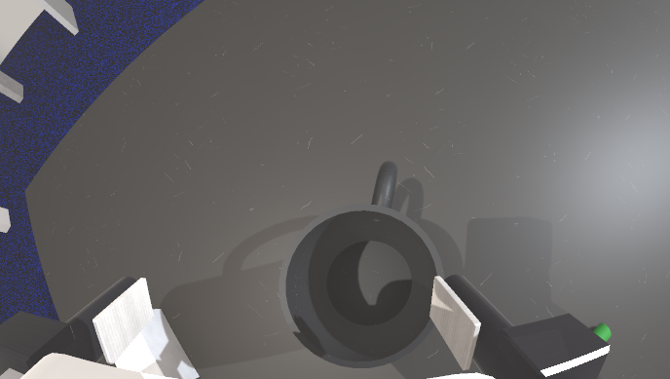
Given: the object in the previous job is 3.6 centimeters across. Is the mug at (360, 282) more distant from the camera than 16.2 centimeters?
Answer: Yes
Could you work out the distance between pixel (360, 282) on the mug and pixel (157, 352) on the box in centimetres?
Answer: 17.3 centimeters
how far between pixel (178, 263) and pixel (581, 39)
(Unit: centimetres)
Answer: 49 centimeters
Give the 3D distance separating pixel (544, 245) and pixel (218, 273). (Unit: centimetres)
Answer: 27.4 centimeters
